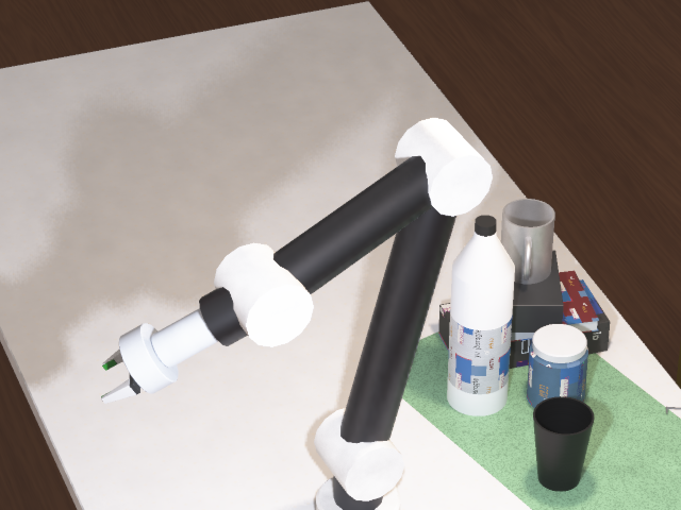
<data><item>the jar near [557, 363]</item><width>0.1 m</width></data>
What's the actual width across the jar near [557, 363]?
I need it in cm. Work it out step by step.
Actual size = 10.0 cm (as stated)
Answer: 10.0 cm
